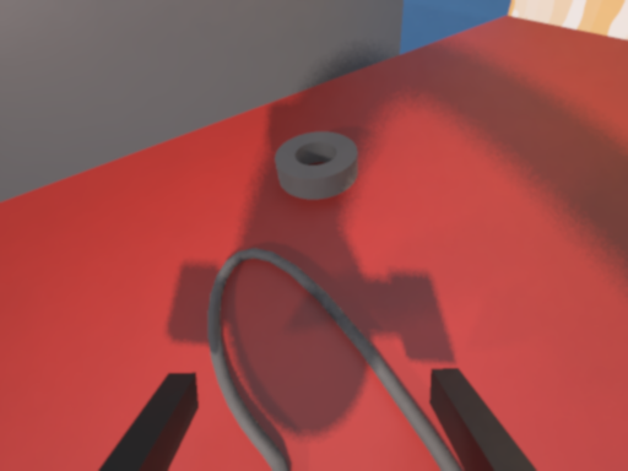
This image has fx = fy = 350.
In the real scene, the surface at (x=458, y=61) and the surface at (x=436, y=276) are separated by 31.5 cm, point to point.
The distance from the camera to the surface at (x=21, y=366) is 18.7 cm.
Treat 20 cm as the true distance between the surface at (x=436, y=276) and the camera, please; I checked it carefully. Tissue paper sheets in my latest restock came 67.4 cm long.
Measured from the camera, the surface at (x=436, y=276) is 20 cm away.
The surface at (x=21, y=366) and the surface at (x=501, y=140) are 35.8 cm apart.
